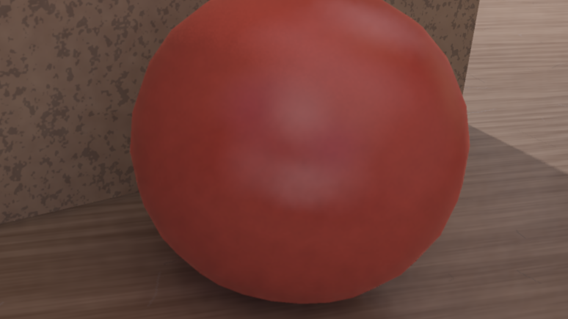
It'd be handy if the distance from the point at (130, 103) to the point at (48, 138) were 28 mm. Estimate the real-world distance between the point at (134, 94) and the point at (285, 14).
The 3D distance between the point at (134, 94) and the point at (285, 14) comes to 70 mm.
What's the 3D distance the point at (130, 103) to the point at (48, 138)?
As the crow flies, the point at (130, 103) to the point at (48, 138) is 24 mm.
